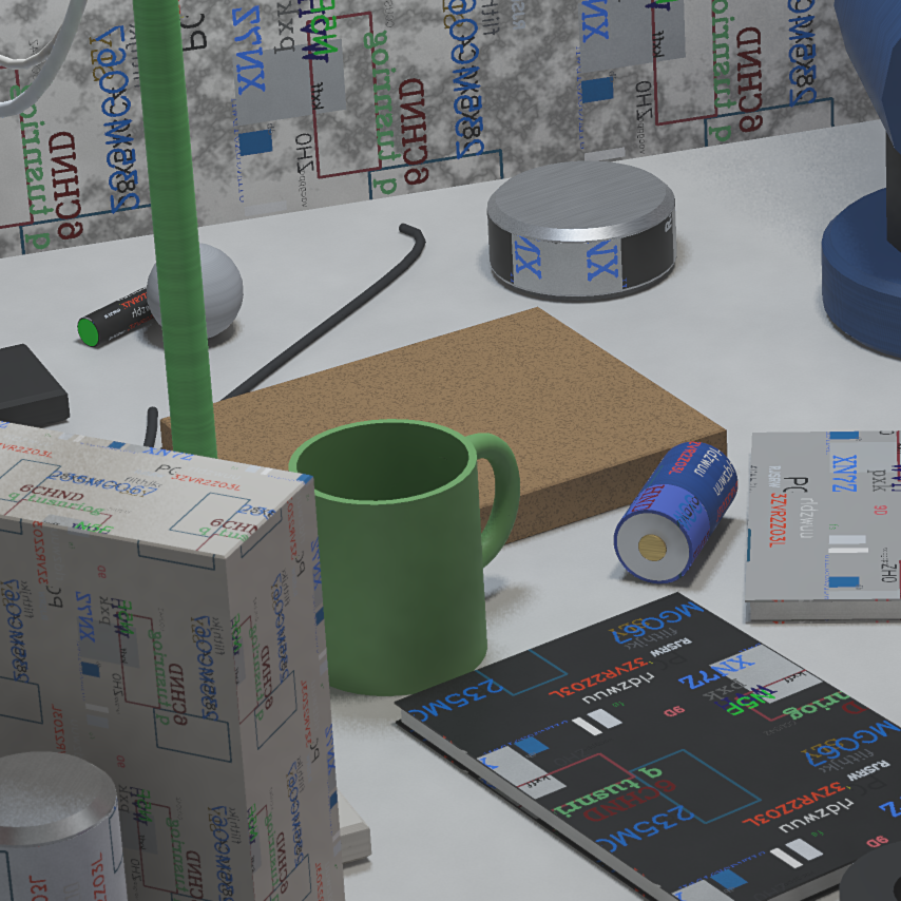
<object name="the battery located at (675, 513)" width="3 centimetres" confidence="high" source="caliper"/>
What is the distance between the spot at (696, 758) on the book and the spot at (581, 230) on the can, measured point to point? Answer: approximately 39 centimetres
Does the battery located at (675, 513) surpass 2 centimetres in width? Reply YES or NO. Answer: YES
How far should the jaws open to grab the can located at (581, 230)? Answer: approximately 8 centimetres
